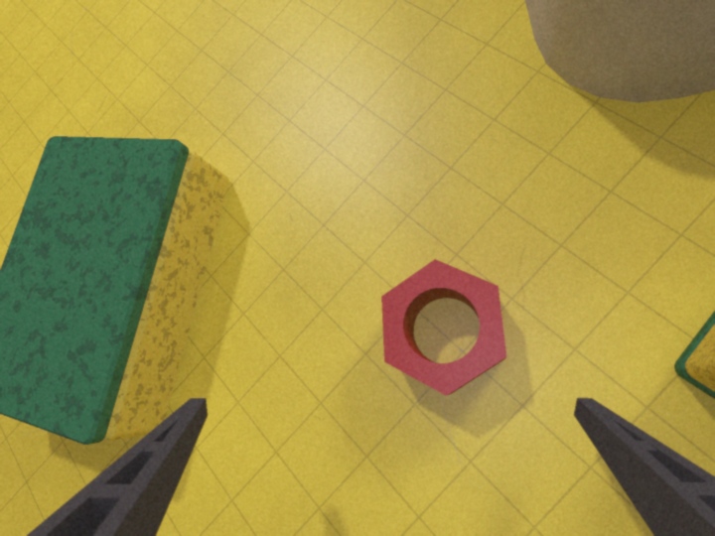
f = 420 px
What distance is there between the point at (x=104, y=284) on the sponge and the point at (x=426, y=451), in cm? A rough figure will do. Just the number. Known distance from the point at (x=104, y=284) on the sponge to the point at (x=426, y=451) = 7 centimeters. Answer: 7
